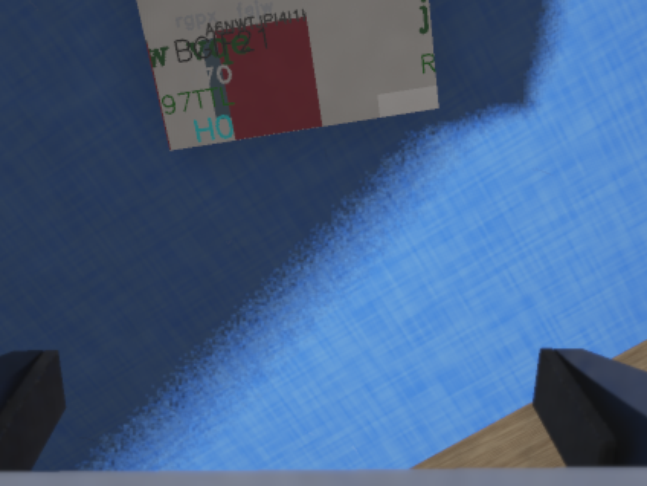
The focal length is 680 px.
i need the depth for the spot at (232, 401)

440 mm

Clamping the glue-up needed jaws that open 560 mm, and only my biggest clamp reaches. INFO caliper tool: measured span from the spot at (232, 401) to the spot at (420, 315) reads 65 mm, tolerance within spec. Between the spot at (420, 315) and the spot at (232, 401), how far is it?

65 mm

